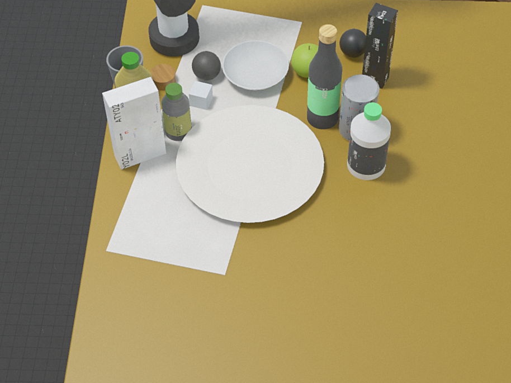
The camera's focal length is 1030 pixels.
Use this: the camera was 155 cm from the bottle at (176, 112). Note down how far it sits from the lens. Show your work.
Depth = 155.0 cm (from the question)
No estimate is needed, so the answer is 155.0 cm.
